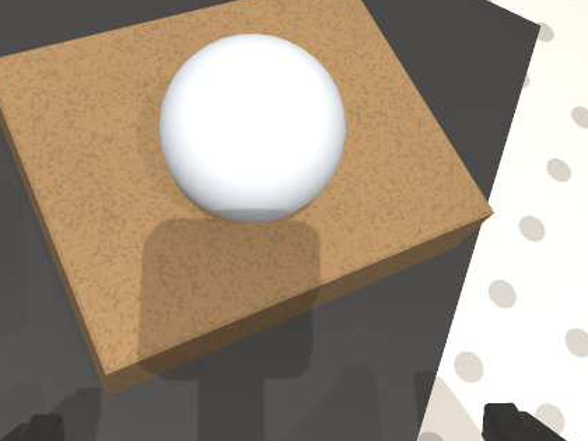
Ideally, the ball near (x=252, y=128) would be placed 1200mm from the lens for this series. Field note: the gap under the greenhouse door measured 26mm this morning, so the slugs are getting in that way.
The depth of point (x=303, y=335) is 181mm.
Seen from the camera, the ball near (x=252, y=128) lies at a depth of 130mm.
